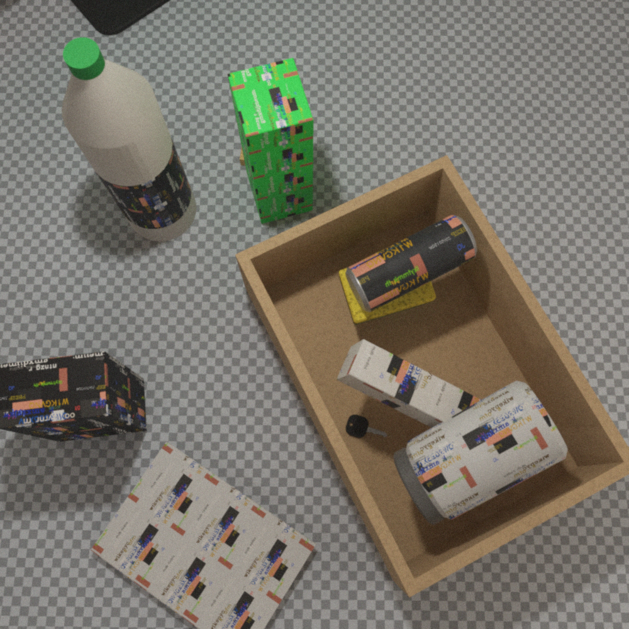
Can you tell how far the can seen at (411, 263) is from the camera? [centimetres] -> 68.4
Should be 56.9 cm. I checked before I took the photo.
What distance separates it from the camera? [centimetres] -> 56.9
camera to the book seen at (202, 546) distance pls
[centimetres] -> 60.7
